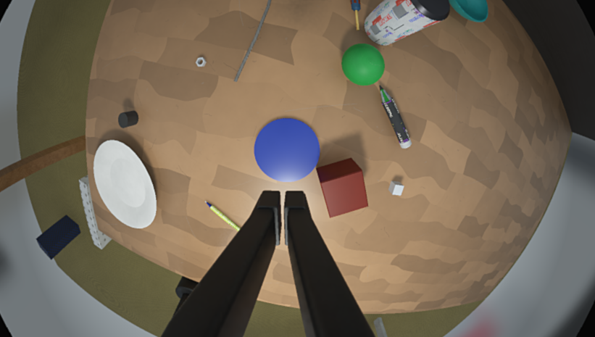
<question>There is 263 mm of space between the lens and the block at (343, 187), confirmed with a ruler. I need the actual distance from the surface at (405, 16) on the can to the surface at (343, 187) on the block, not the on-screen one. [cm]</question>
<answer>21.9 centimeters</answer>
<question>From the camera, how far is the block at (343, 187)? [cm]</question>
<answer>26.3 centimeters</answer>
